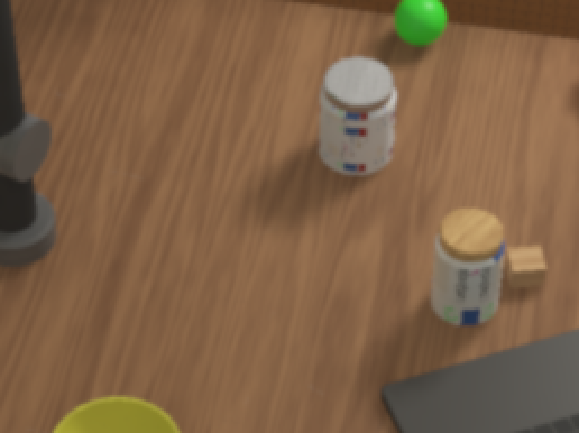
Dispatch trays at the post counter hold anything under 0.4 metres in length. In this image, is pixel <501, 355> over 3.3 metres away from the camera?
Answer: No
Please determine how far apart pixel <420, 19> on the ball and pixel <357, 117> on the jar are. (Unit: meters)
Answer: About 0.2 metres
